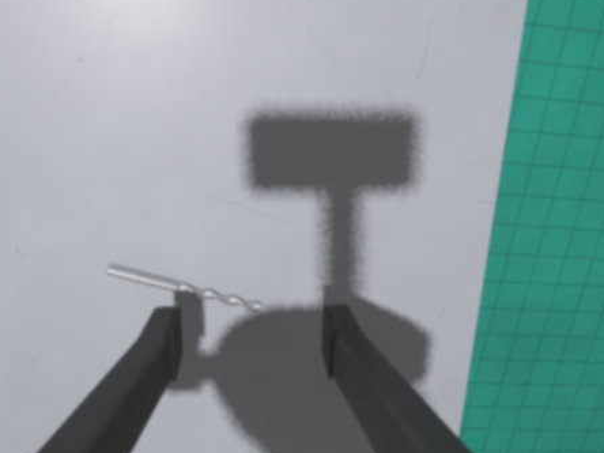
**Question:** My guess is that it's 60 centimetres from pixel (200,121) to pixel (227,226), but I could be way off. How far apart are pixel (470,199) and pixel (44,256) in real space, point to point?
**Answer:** 18.8 centimetres

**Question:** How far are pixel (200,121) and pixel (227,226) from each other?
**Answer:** 4.7 centimetres

